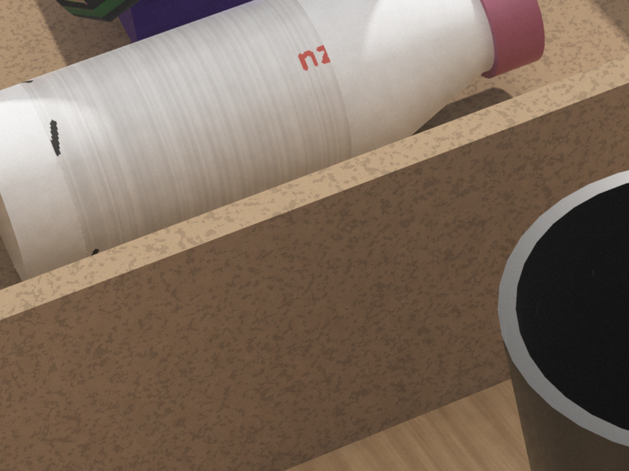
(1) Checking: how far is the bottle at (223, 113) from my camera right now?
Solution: The camera is 47.4 cm from the bottle at (223, 113).
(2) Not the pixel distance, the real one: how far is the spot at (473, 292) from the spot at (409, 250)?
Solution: Close to 2.4 cm.
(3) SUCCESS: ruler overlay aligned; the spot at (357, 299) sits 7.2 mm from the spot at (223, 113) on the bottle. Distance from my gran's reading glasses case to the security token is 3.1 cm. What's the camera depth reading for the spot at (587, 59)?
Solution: I'd say 53.3 cm.
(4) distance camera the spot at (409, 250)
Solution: 42.1 cm or so.
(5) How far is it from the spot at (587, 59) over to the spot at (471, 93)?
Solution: Looks like 3.2 cm.
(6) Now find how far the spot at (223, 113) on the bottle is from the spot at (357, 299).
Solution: I think there's been a mix-up: it looks like 7.2 cm, not 7.2 mm.
